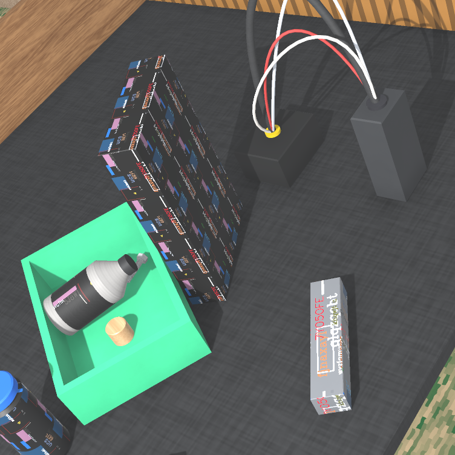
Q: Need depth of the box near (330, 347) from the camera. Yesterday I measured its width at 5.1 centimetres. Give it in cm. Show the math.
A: True size ≈ 5.1 cm (given)
Edges: (310, 346), (349, 345)
Apparent size = √((349 − 310)² + (346 − 345)²) = 39 px
Focal length ≈ 860 px
Distance = focal length × true size ÷ apparent size = 860 × 5.1 ÷ 39 = 112.5 cm
